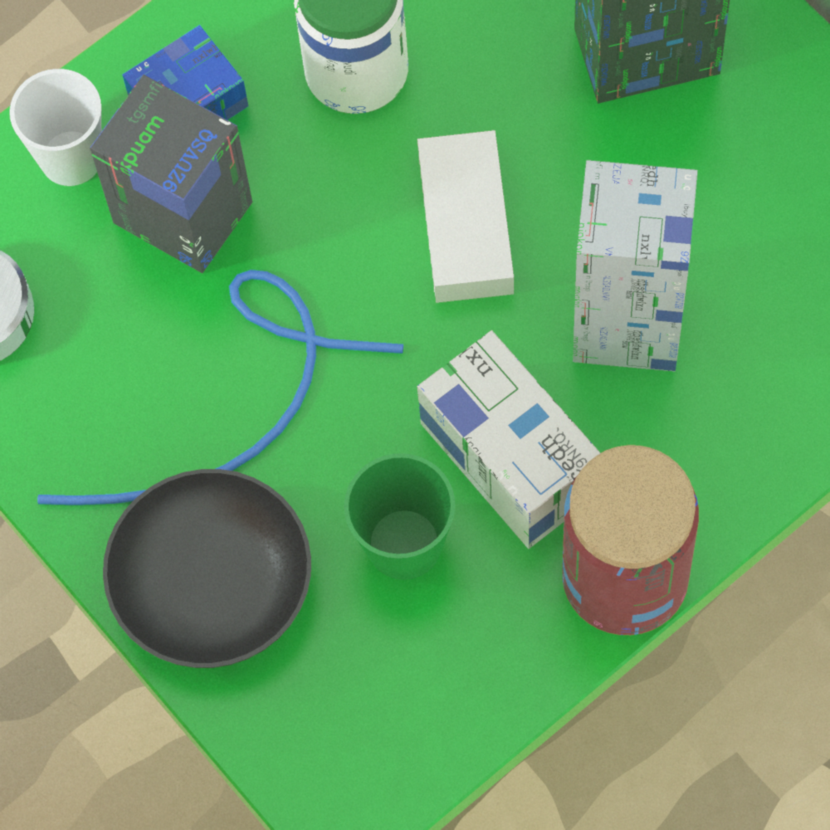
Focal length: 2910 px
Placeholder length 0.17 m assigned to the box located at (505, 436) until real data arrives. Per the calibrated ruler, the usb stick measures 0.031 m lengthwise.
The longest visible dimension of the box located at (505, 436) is 0.12 m.
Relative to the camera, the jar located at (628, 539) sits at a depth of 1.85 m.
